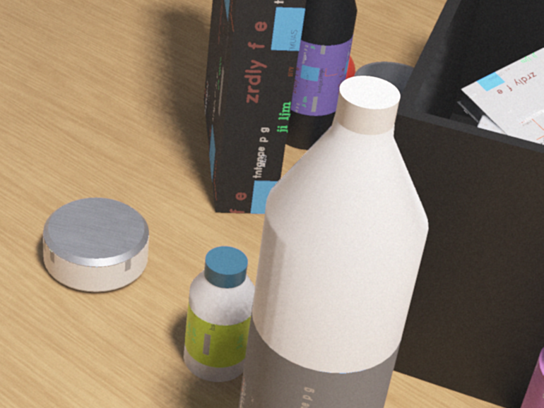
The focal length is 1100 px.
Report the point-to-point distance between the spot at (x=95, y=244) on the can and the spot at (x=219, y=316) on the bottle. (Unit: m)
0.144 metres
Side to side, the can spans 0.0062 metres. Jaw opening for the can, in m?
I think there's been a mix-up: it looks like 0.082 metres, not 0.0062 metres.
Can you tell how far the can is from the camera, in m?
That's 0.865 metres.
